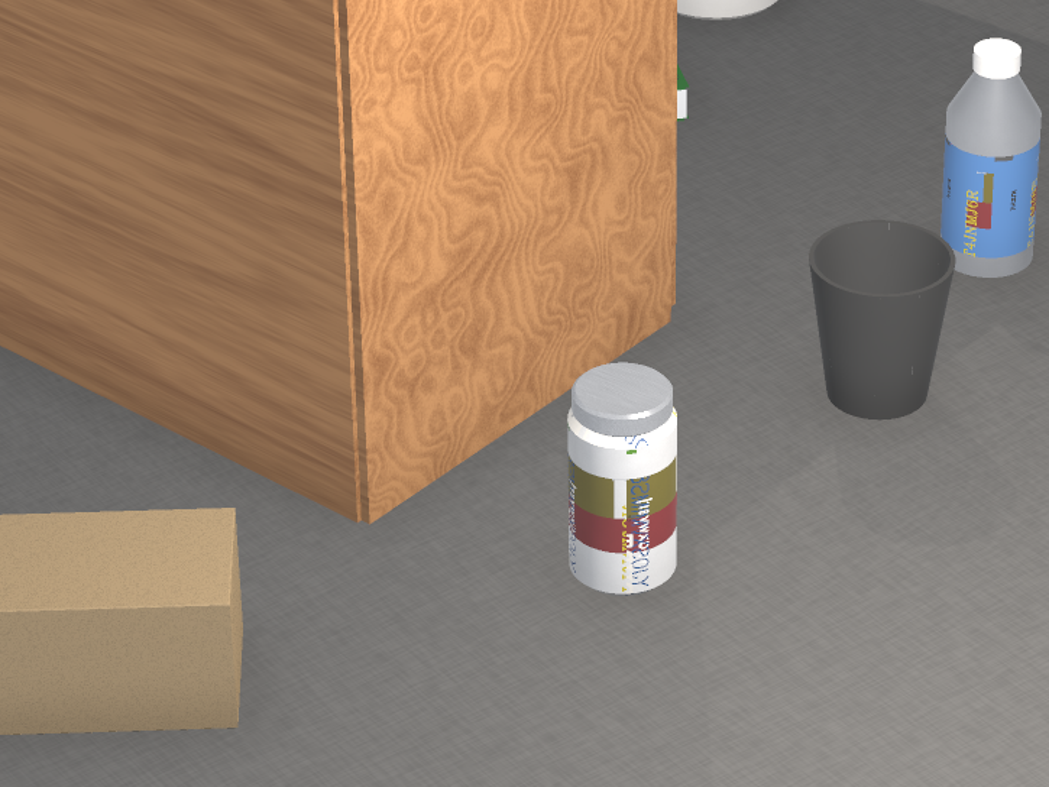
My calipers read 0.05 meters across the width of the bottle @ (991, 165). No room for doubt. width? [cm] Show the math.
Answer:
Physical size ≈ 5.0 cm (from the question)
No estimate is needed, so the answer is 5.0 cm.
